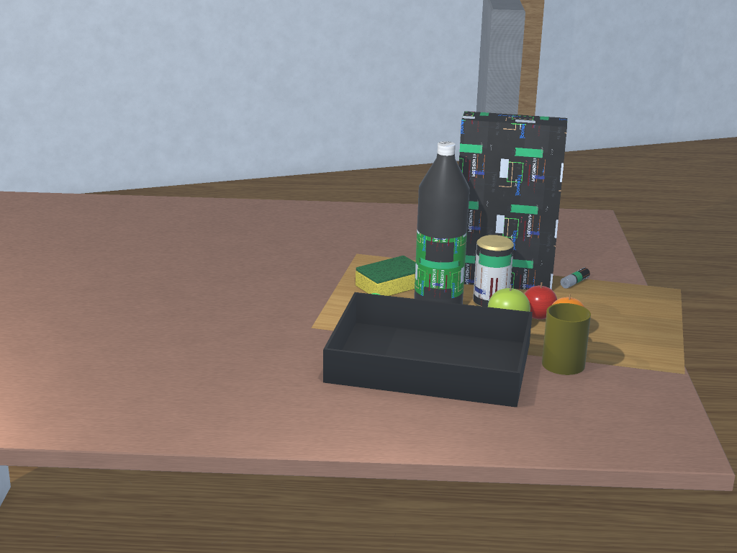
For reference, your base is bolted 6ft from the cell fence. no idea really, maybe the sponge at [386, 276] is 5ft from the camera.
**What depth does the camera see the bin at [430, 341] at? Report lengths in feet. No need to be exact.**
6ft.

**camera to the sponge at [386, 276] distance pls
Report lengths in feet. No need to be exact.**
7ft.

